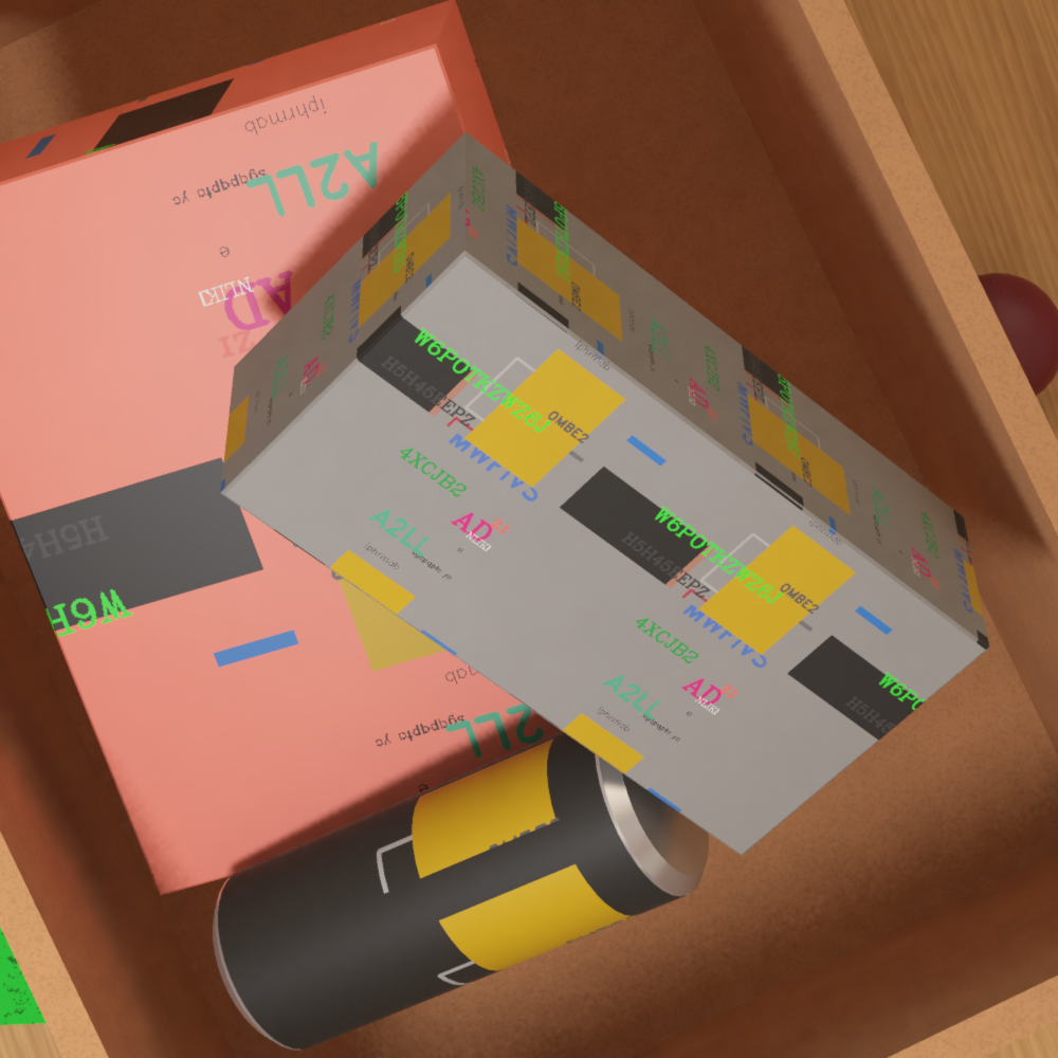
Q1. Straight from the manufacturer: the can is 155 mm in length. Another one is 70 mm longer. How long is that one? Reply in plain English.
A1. That comes to 225 mm.

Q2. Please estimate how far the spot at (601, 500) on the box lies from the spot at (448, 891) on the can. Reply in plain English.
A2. It comes to 152 mm.

